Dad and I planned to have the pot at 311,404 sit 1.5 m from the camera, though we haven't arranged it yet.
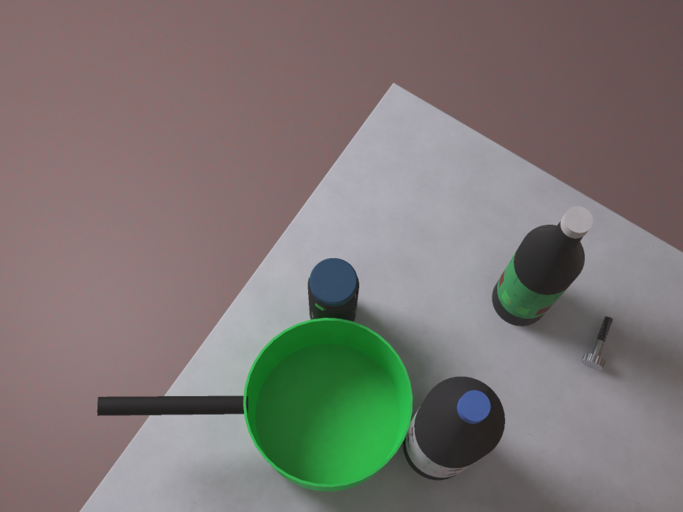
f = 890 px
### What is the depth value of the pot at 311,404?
1.164 m

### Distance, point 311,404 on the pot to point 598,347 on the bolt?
0.386 m

